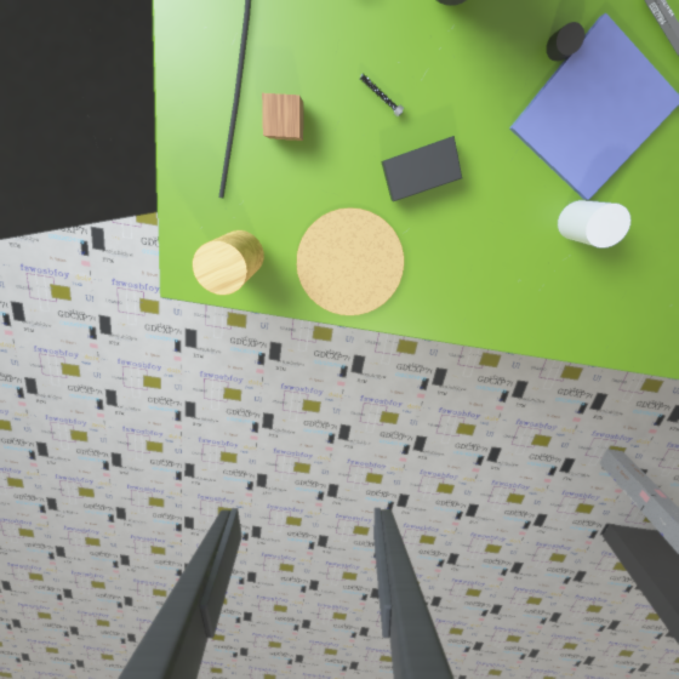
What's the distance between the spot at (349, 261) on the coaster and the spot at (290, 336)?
around 0.969 metres

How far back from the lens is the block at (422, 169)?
around 0.315 metres

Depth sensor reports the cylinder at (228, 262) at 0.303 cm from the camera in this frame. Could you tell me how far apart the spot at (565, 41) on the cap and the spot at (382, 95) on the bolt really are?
around 0.137 metres

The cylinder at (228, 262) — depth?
0.303 cm can't be right. It looks like about 0.303 metres.

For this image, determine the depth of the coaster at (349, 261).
around 0.363 metres

